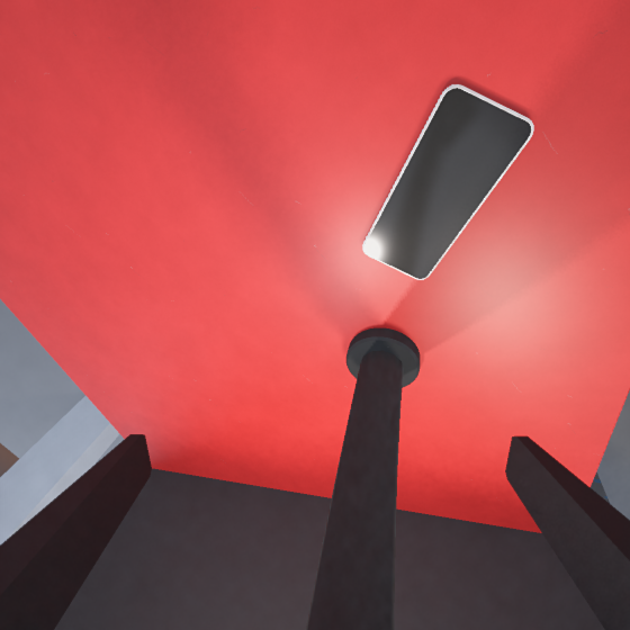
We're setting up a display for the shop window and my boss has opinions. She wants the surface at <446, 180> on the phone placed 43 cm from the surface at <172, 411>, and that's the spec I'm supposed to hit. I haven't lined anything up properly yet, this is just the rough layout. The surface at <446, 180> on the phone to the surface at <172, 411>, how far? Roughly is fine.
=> It's about 62 cm.
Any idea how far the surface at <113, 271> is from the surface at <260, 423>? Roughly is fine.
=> roughly 34 cm
